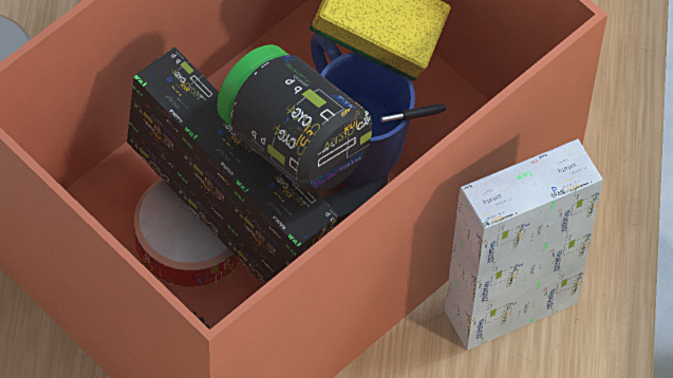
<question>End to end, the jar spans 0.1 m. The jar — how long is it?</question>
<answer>0.1 m</answer>
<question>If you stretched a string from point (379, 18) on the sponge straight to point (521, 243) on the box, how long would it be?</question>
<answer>0.2 m</answer>
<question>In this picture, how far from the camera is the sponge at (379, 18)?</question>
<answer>2 m</answer>
